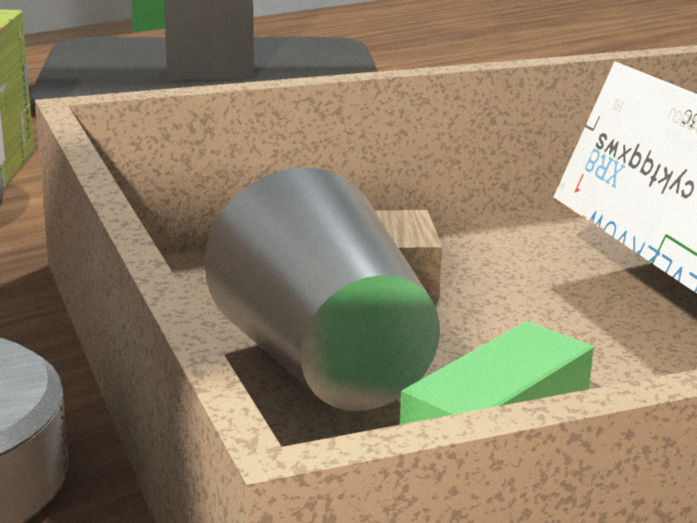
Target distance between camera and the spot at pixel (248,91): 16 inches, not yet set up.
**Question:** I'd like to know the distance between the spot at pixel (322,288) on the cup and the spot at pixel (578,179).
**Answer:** 6.5 inches

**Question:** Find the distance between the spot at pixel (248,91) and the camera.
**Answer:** 21.3 inches

